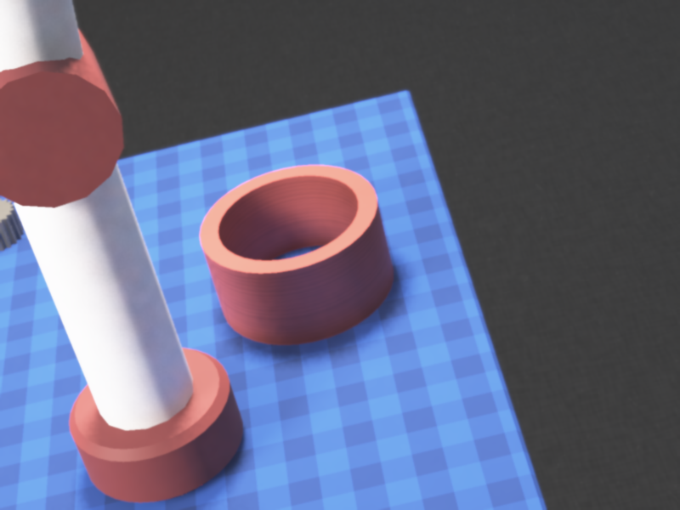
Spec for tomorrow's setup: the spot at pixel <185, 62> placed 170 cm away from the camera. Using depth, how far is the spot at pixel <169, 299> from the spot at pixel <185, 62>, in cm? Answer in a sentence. The vector from the spot at pixel <169, 299> to the spot at pixel <185, 62> has a length of 198 cm.
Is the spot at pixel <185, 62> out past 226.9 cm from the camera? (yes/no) Yes
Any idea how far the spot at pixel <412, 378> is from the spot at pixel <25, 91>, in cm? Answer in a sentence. Going straight from the spot at pixel <412, 378> to the spot at pixel <25, 91> covers 25.5 cm.
